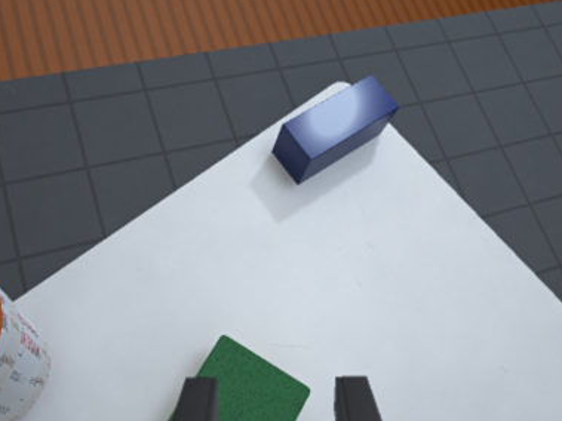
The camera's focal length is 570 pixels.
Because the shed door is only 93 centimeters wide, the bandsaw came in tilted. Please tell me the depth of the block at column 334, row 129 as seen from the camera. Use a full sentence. Relative to the camera, the block at column 334, row 129 sits at a depth of 38.8 centimeters.
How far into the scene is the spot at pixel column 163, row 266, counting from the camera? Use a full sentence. The camera is separated from the spot at pixel column 163, row 266 by 36.6 centimeters.
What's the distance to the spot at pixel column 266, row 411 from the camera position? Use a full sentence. The spot at pixel column 266, row 411 is at a depth of 30.9 centimeters.
